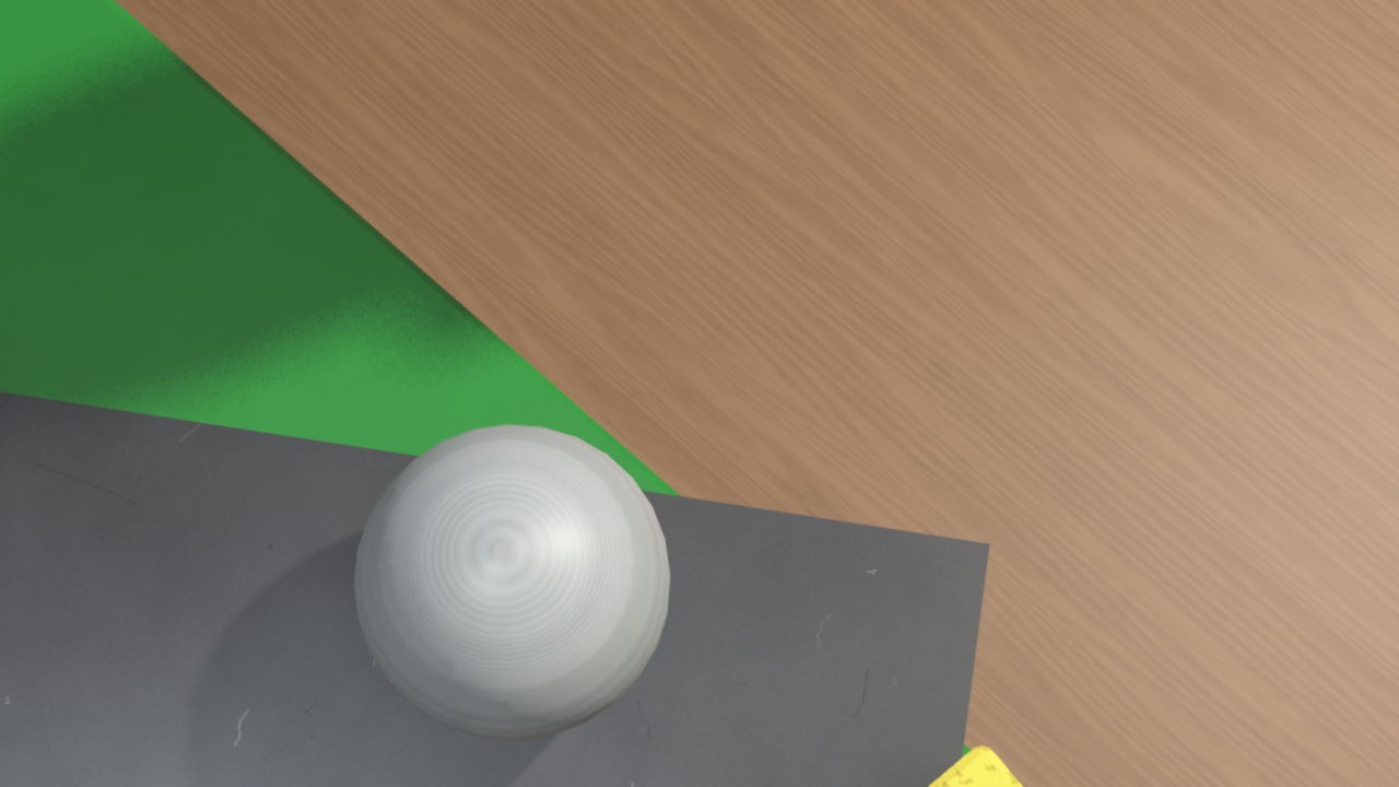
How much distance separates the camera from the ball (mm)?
515
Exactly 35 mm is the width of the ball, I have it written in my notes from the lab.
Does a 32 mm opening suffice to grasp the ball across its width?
No.
